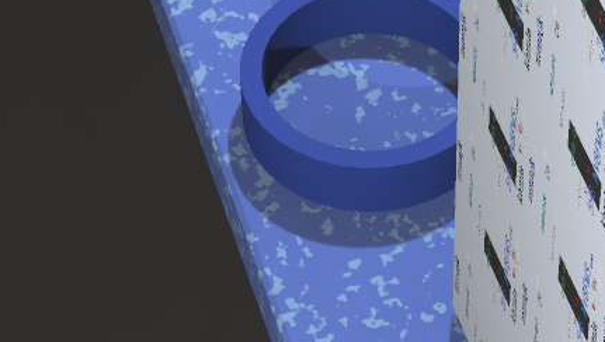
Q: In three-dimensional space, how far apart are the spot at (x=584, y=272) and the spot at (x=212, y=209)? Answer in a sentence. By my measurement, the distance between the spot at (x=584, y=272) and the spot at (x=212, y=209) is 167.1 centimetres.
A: Taking depth into account, the spot at (x=584, y=272) and the spot at (x=212, y=209) are 167.1 centimetres apart.
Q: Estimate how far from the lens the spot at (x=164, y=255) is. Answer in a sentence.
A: The spot at (x=164, y=255) has a depth from the camera of 254.5 centimetres.
